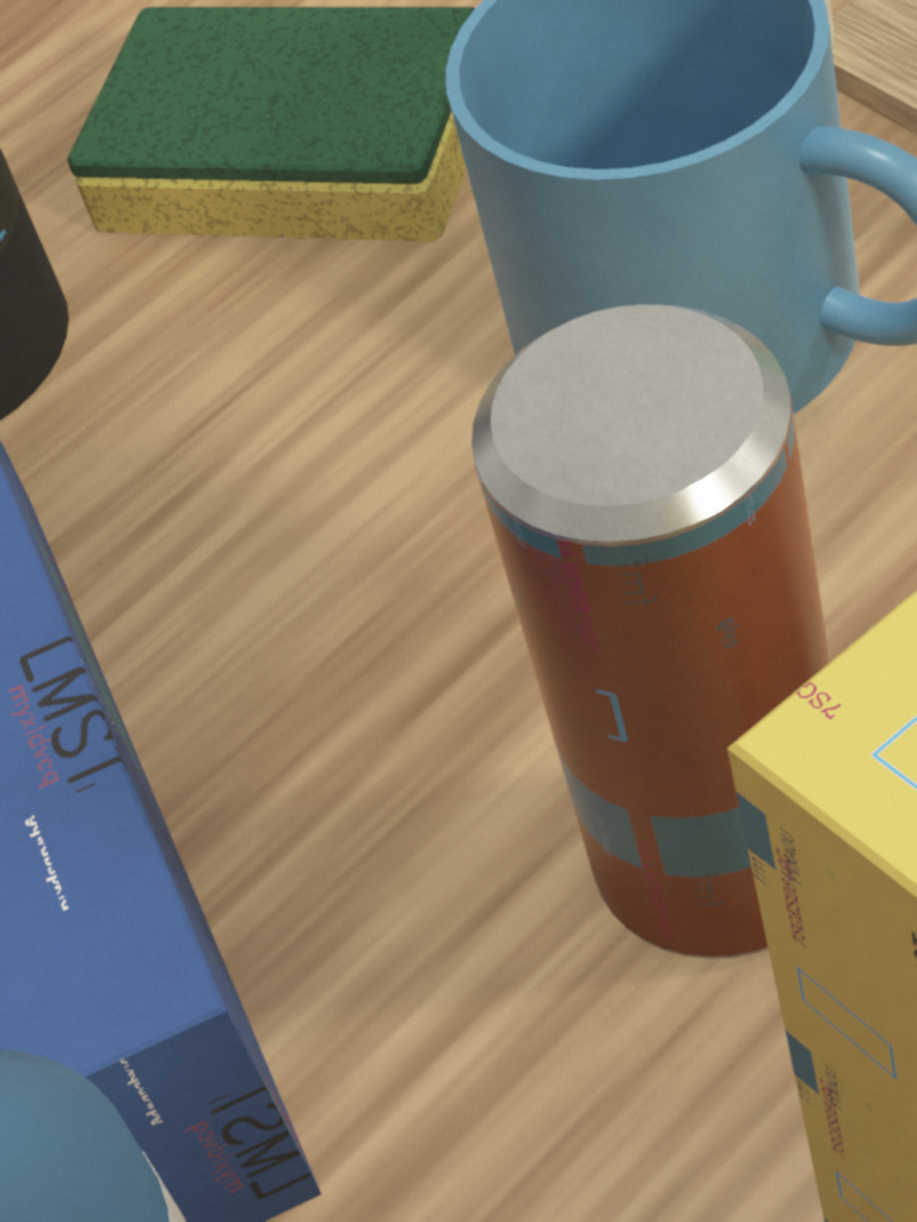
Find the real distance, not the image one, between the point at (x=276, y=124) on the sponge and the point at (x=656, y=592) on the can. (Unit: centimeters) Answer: 28 centimetres.
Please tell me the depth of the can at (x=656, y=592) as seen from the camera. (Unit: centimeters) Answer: 42.2 centimetres.
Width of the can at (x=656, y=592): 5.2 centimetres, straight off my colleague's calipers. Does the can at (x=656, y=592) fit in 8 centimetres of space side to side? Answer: Yes.
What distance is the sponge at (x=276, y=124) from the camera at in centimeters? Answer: 66.4 centimetres.
